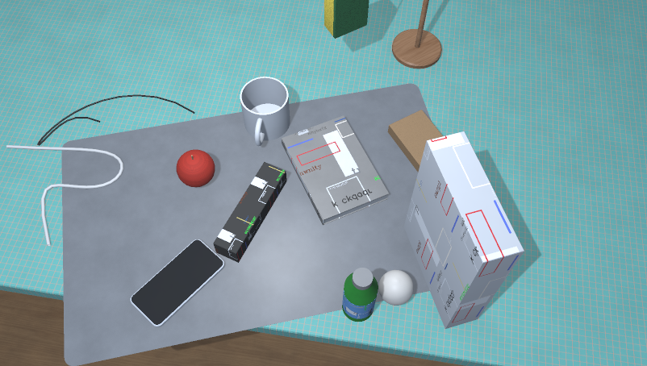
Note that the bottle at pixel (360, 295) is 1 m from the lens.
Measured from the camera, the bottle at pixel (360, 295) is 1 m away.
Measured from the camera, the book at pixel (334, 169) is 1.223 m away.
